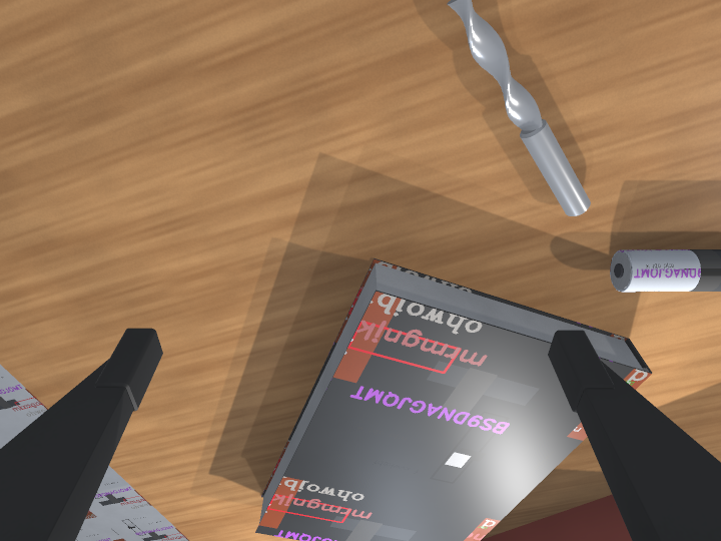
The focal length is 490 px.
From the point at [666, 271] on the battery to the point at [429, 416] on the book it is 14.4 cm.
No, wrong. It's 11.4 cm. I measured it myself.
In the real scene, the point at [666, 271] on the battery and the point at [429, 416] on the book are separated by 11.4 cm, point to point.
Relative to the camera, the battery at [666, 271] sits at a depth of 18.5 cm.
